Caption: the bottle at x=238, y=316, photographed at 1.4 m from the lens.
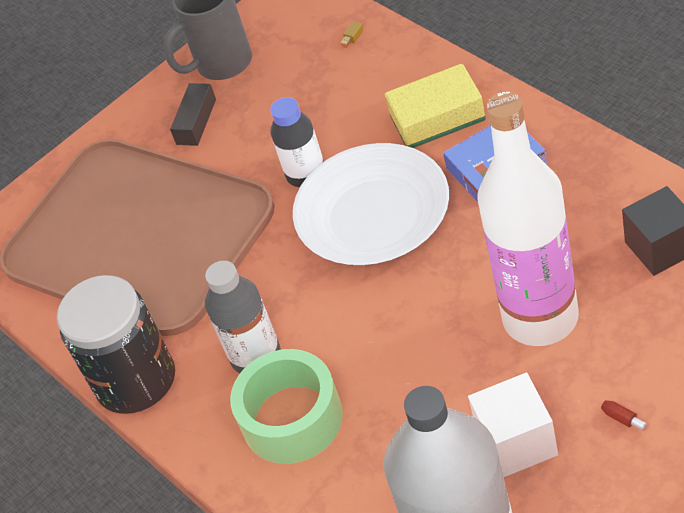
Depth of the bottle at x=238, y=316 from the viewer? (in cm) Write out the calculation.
Depth ≈ 140.0 cm, as given
So the depth is 140.0 cm.
